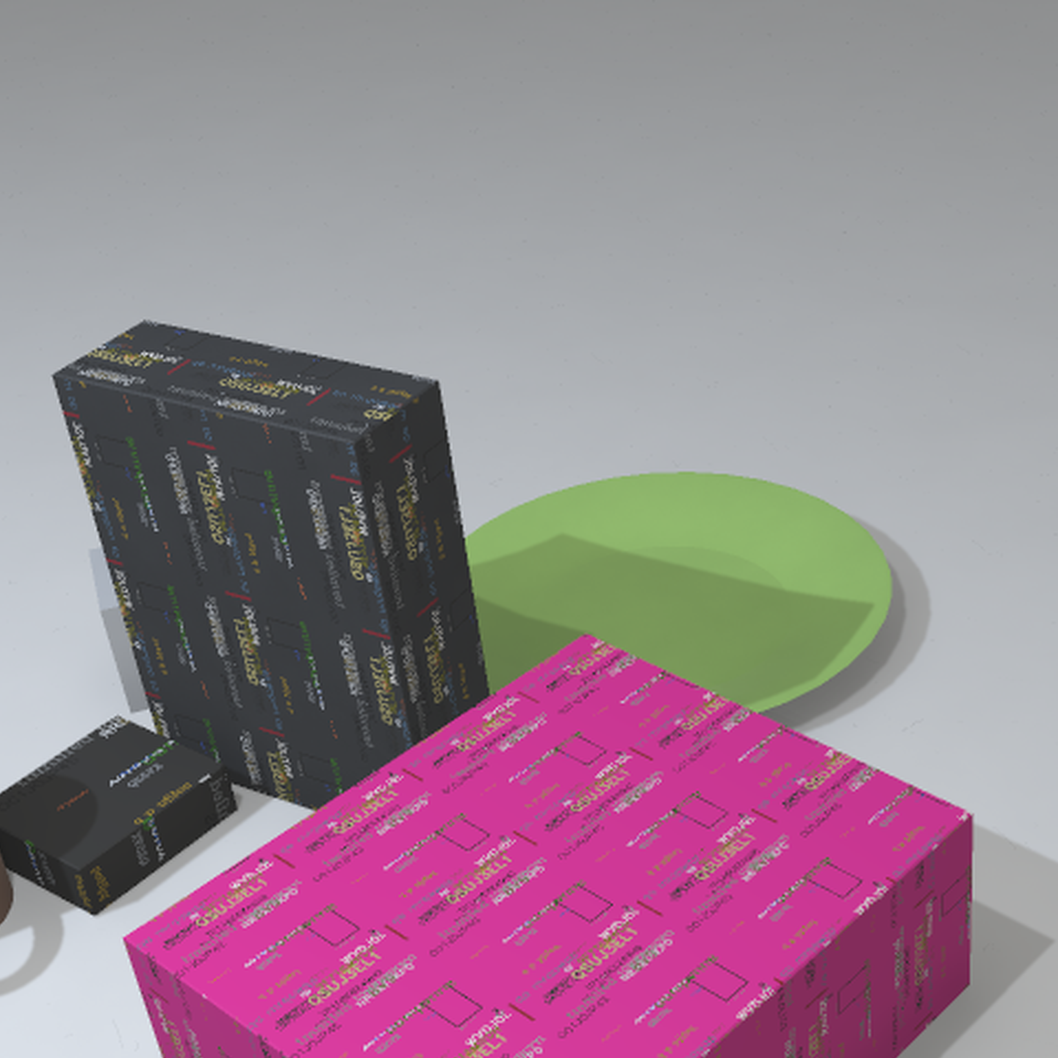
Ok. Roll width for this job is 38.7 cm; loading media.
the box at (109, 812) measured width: 9.2 cm
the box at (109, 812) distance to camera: 84.6 cm
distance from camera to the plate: 102.1 cm
